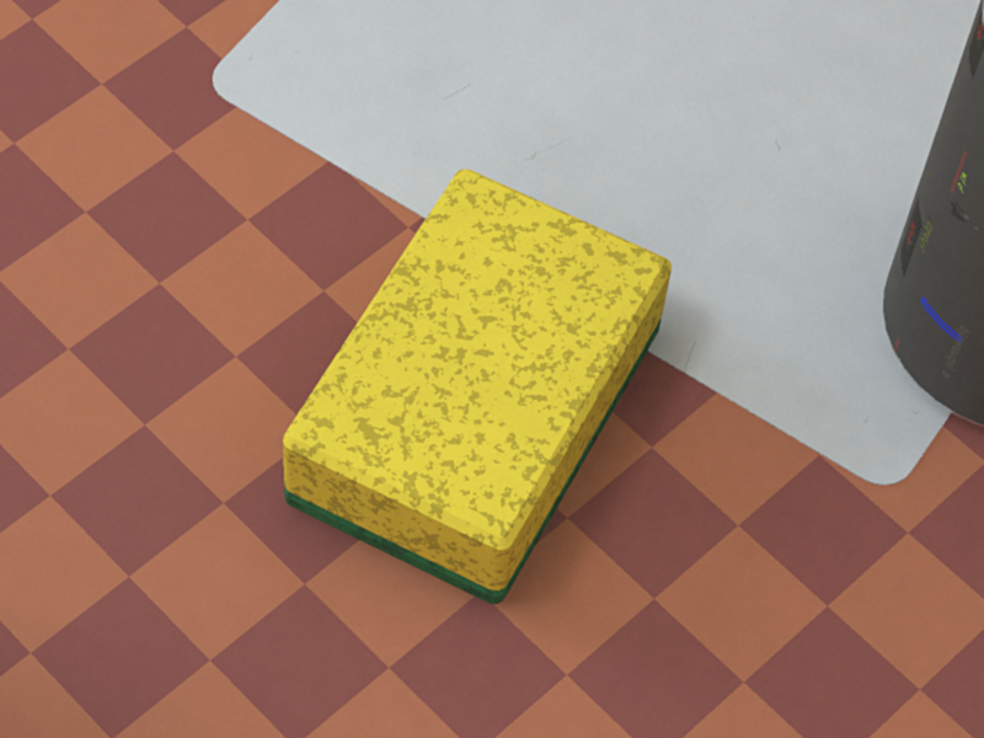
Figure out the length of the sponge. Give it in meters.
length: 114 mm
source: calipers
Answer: 0.114 metres.
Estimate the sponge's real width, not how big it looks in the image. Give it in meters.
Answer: About 0.077 metres.
